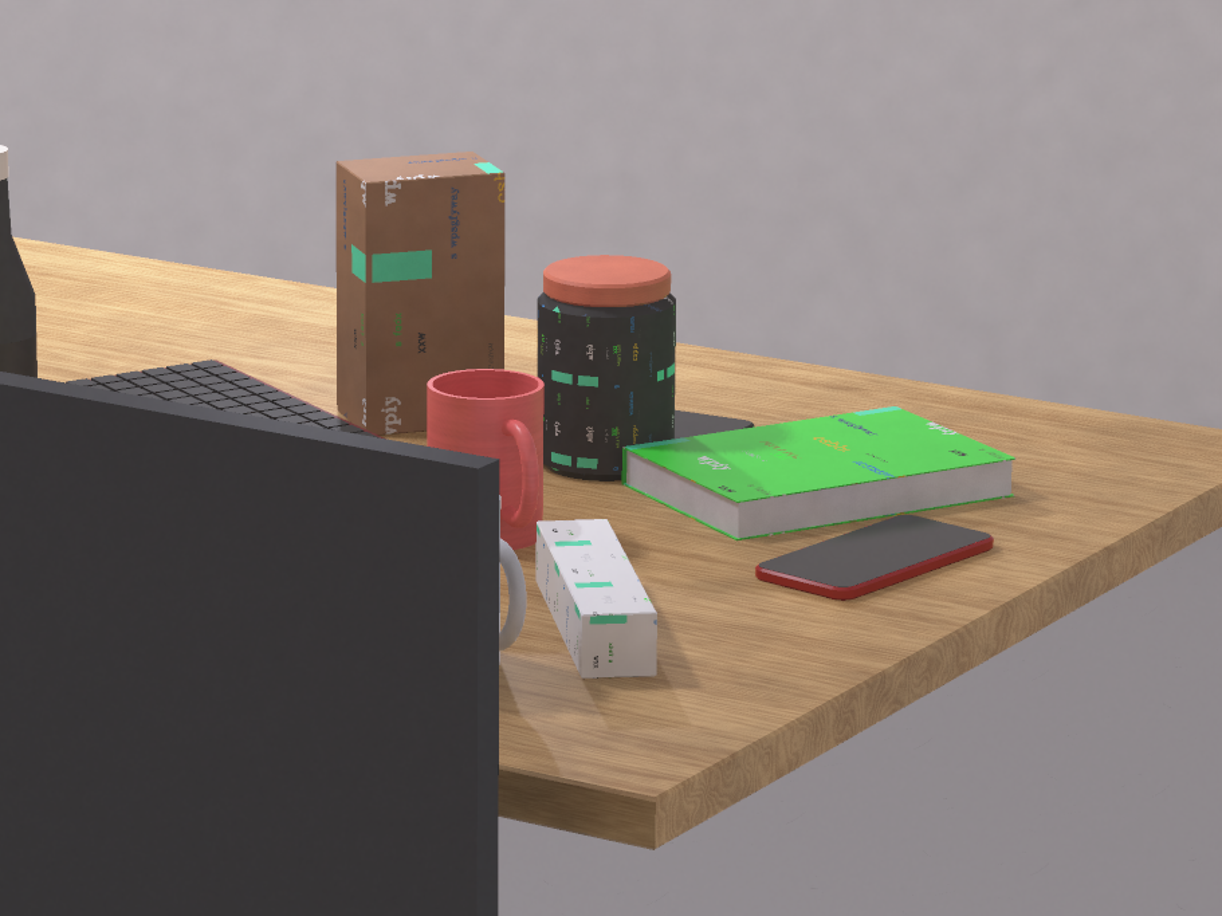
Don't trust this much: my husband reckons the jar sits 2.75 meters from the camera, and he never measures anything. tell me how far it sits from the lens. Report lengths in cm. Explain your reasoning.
Real span: about 8.8 cm
Edge pixels: (537, 368), (675, 368)
Span in pixels = 675 - 537 = 138 px
Focal length: about 5440 px
Distance from the camera = focal length * real span / span in pixels = 5440 * 8.8 / 138 = 346.9 cm
